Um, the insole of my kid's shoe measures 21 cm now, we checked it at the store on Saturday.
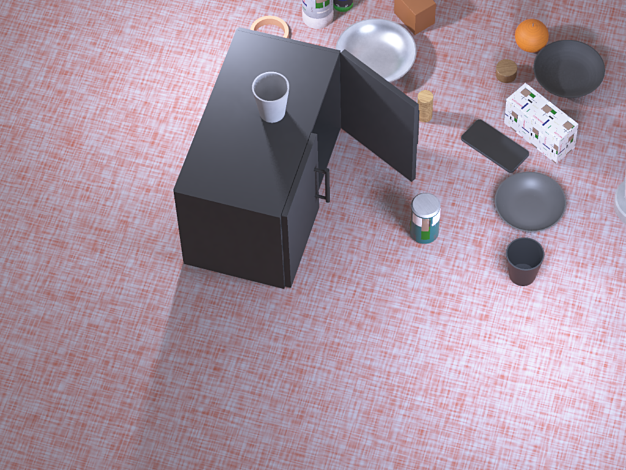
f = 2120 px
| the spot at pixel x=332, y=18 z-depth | 516 cm. |
